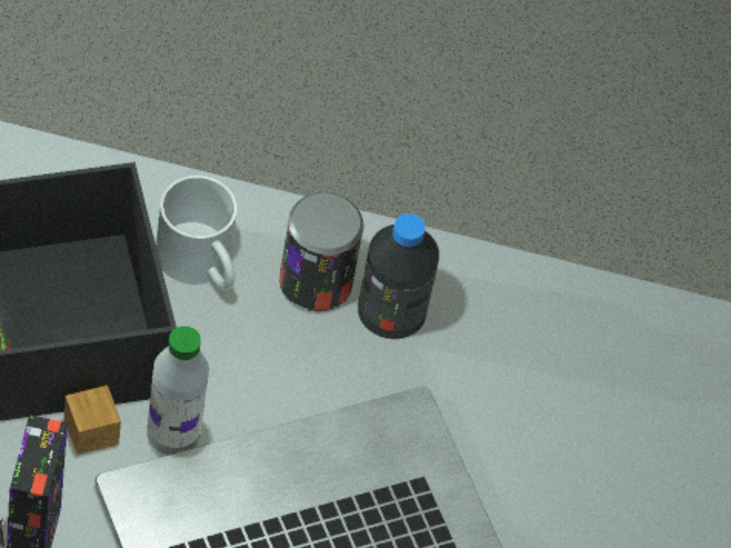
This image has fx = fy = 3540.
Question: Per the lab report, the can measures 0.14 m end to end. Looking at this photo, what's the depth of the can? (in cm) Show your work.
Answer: Physical size = 14.0 cm (as stated)
Edge pixels: (309, 310), (332, 192)
Size in pixels = √((332 - 309)² + (310 - 192)²) = 120 px
Depth = focal length × physical size / size in pixels = 3540 × 14.0 / 120 = 413.0 cm
